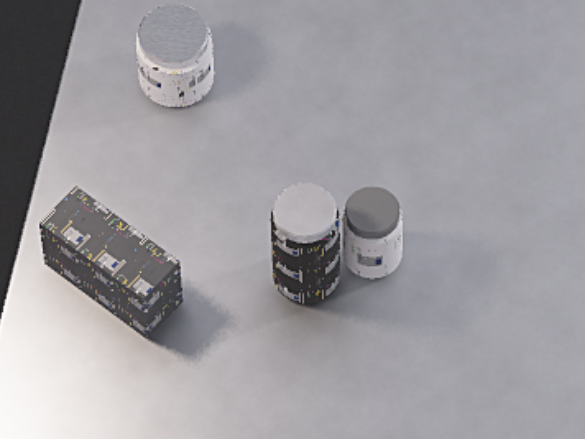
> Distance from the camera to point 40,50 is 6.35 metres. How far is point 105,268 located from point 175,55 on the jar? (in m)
approx. 0.28 metres
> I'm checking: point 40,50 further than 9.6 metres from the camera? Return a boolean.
false
